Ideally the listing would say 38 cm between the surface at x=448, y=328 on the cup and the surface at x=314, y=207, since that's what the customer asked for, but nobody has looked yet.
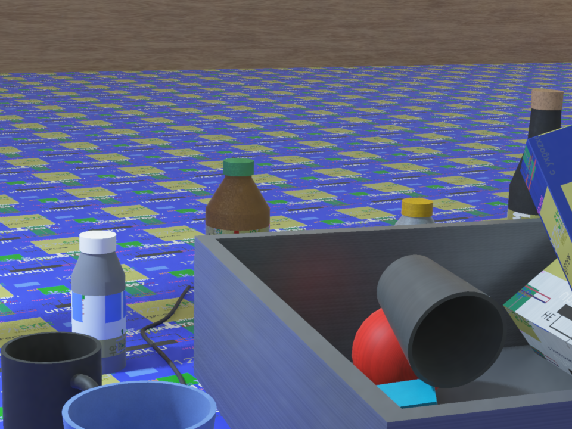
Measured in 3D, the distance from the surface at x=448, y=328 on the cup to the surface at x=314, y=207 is 85.2 cm.
